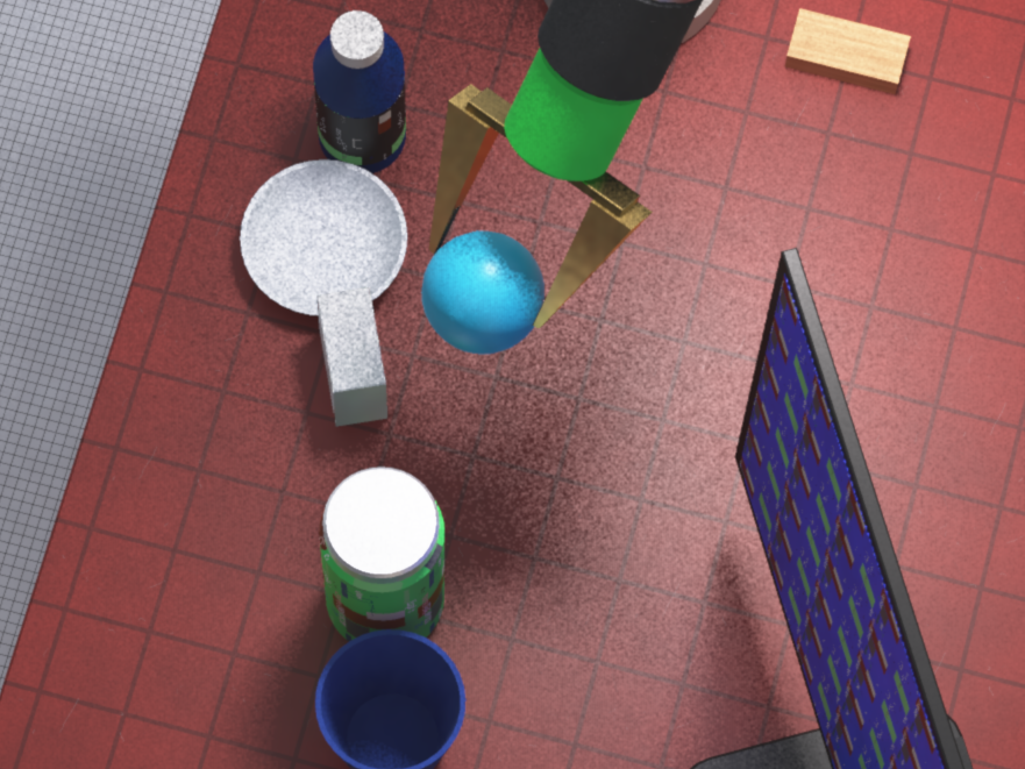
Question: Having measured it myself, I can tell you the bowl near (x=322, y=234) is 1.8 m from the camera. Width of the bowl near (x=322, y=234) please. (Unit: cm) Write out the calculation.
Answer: Depth: about 180.0 cm (your figure)
Opposite edges: (243, 257), (402, 213)
Apparent span = sqrt((402 - 243)^2 + (257 - 213)^2) = 165 px
Focal length: about 3850 px
Actual span = depth * apparent span / focal length = 180.0 * 165 / 3850 = 7.7 cm
